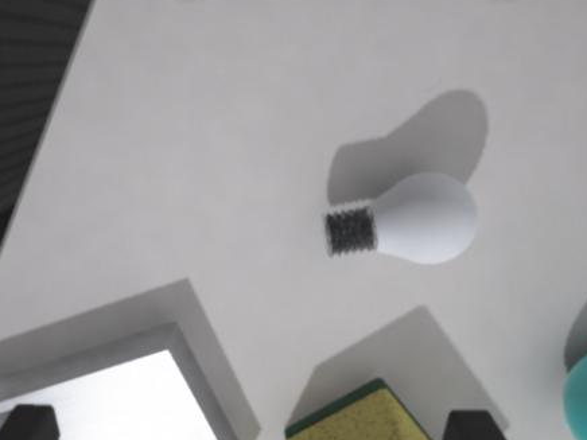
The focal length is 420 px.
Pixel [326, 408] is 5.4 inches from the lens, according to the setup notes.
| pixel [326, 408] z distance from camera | 5.4 inches |
